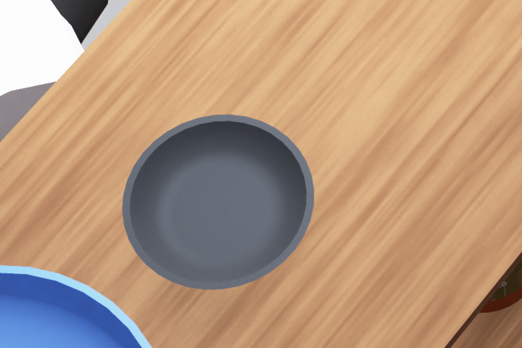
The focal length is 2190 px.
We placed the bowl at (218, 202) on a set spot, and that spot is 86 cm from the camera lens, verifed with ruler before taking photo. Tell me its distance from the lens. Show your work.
Distance = 86.0 cm (given)
No estimate is needed, so the answer is 86.0 cm.
